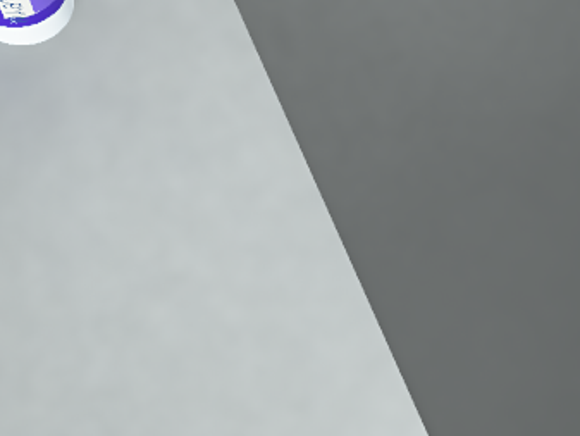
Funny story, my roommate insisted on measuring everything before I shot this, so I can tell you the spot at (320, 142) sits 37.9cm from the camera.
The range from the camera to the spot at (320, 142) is 37.9cm.
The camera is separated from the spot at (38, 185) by 35.2cm.
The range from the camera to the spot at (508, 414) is 35.3cm.
